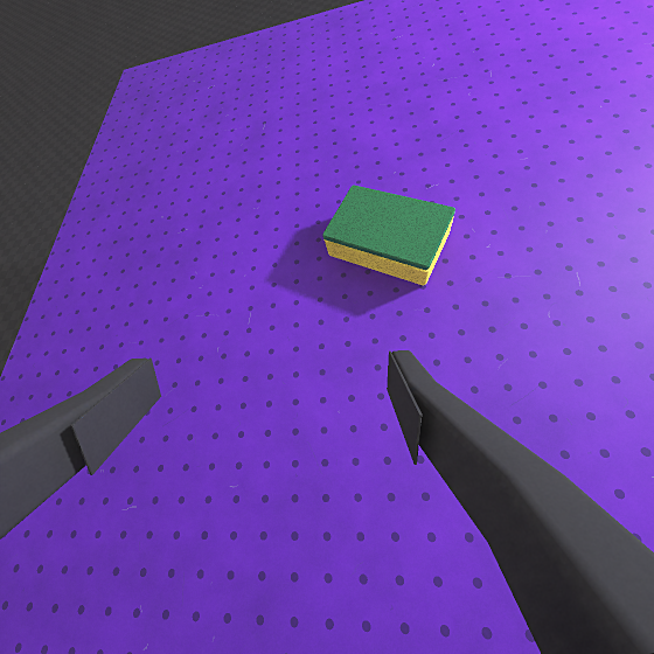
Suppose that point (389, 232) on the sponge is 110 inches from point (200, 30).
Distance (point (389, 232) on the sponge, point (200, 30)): 110 inches
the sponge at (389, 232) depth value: 10.2 inches
